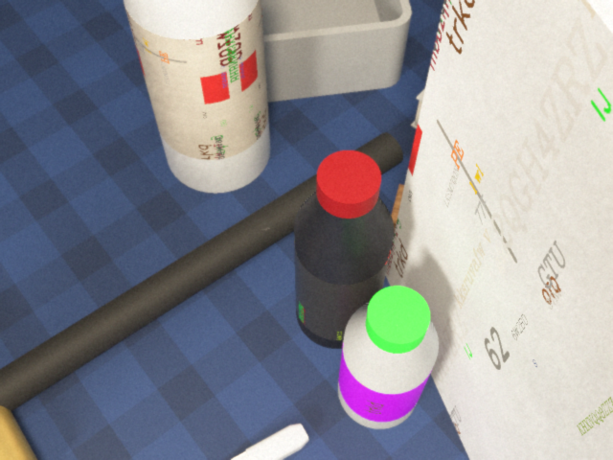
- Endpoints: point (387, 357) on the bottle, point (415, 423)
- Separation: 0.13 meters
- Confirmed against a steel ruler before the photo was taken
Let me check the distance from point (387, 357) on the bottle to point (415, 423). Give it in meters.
0.13 meters
